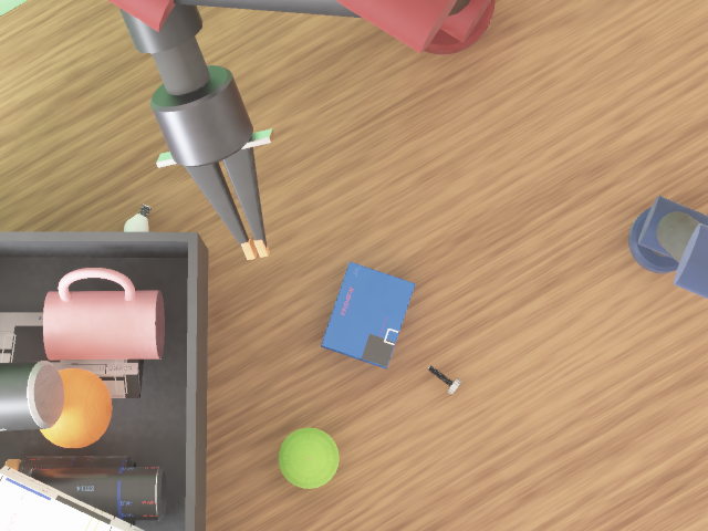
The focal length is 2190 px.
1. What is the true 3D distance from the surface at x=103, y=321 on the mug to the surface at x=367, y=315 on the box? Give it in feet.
As the crow flies, the surface at x=103, y=321 on the mug to the surface at x=367, y=315 on the box is 0.9 feet.
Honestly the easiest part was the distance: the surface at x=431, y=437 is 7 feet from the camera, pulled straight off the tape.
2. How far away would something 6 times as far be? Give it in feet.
Going by the figure you gave, it's 42 feet.
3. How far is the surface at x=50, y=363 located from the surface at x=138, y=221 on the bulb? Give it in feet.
From the surface at x=138, y=221 on the bulb to the surface at x=50, y=363 it is 0.7 feet.
